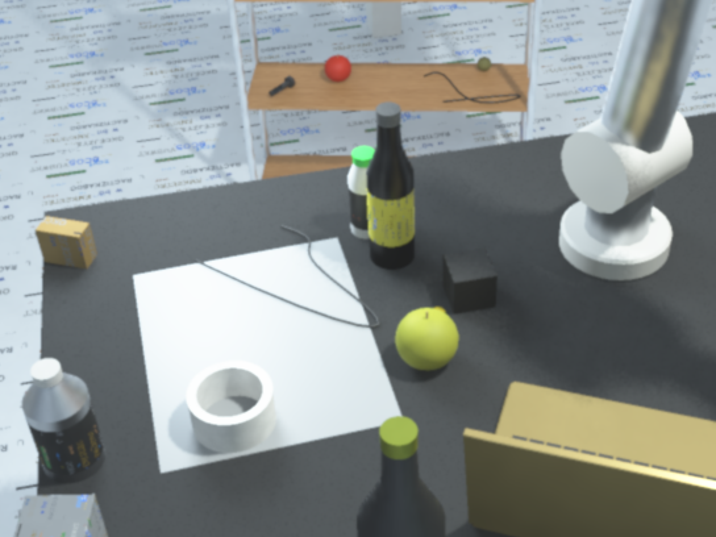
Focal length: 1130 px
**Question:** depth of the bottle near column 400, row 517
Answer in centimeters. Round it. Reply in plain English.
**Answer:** The camera is separated from the bottle near column 400, row 517 by 92 centimeters.

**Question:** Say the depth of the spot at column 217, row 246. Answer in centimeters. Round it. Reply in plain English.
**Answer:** Seen from the camera, the spot at column 217, row 246 lies at a depth of 153 centimeters.

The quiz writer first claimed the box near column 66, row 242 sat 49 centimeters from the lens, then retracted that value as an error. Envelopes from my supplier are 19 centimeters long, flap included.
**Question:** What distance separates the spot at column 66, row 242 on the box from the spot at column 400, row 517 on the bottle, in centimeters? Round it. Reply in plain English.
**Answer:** Going straight from the spot at column 66, row 242 on the box to the spot at column 400, row 517 on the bottle covers 74 centimeters.

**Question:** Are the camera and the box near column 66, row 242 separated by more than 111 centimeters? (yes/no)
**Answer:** yes

